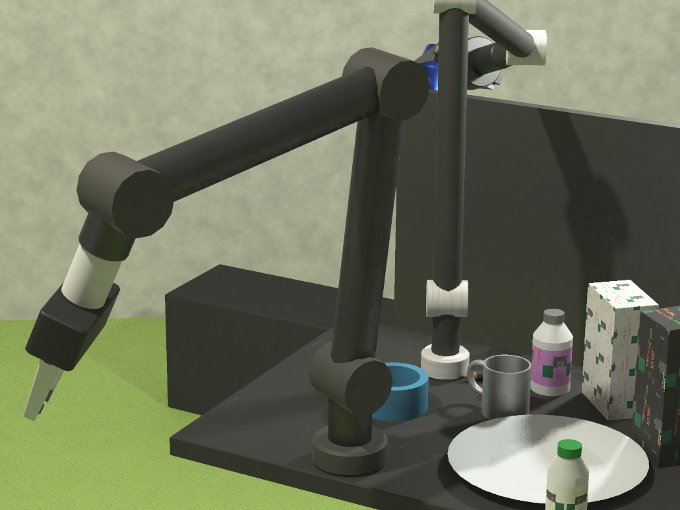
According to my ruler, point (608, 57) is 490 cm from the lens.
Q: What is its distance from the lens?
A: 490 cm.
